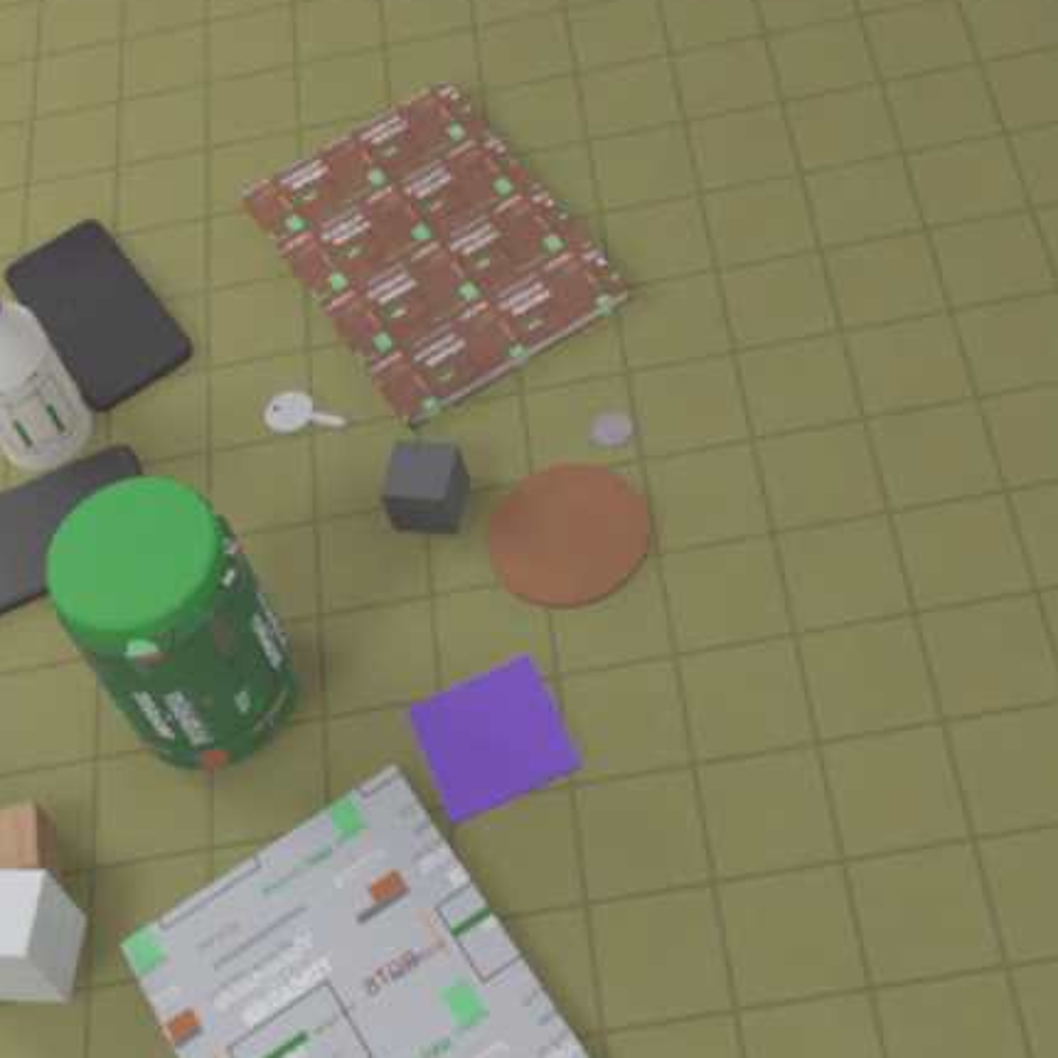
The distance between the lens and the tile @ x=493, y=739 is 1.02 m.
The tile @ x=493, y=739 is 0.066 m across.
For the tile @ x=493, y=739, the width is 0.066 m.
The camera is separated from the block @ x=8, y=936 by 0.941 m.
